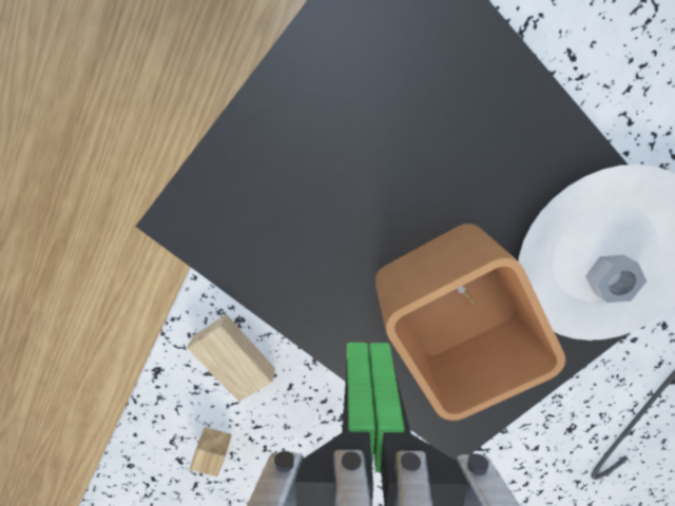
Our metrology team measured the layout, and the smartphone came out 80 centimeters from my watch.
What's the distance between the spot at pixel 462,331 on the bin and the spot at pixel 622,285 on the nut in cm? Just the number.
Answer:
15.3
